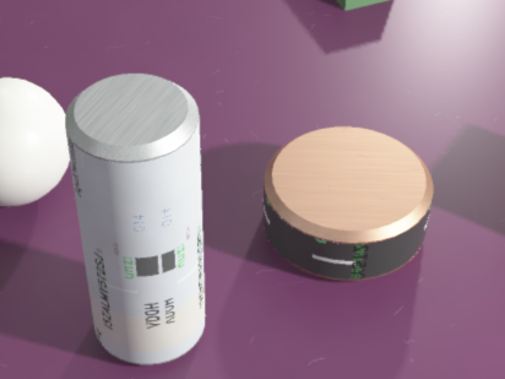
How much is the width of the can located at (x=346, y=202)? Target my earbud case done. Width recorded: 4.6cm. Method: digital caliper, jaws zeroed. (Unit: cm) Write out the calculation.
Depth ≈ 53.1 cm
Endpoints: (264, 200), (431, 207)
Size in pixels = √((431 - 264)² + (207 - 200)²) = 167 px
Focal length ≈ 1070 px
Physical size = depth × size in pixels / focal length = 53.1 × 167 / 1070 = 8.3 cm
